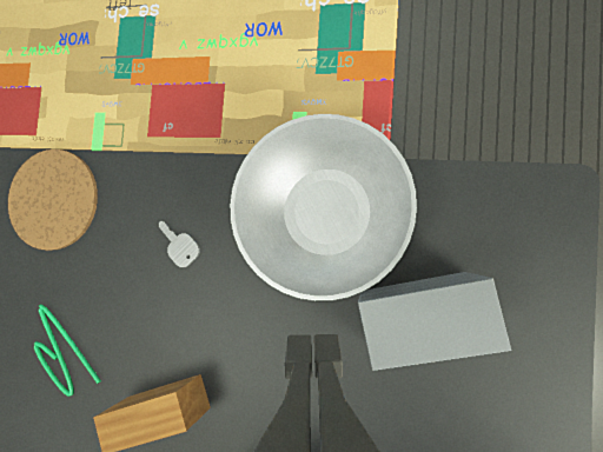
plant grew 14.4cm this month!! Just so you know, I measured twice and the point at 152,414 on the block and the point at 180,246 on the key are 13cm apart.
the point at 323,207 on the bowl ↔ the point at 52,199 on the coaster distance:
25.6cm.
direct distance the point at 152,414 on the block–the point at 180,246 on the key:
13cm.
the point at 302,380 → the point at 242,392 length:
20.5cm.
